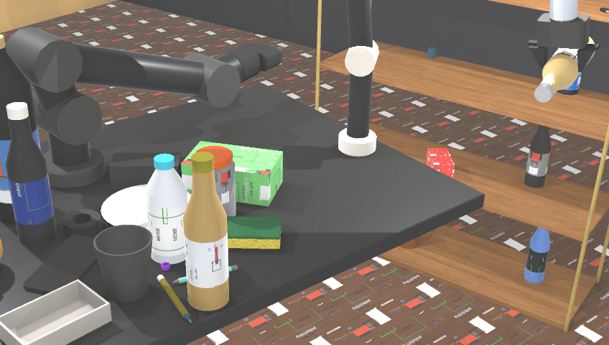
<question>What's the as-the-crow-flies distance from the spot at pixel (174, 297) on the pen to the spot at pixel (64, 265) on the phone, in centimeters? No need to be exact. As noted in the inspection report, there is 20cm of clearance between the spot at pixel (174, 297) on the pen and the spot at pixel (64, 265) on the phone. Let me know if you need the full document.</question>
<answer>It comes to 20cm.</answer>
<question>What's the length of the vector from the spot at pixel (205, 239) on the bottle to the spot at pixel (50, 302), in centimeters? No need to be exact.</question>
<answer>I get 25cm.</answer>
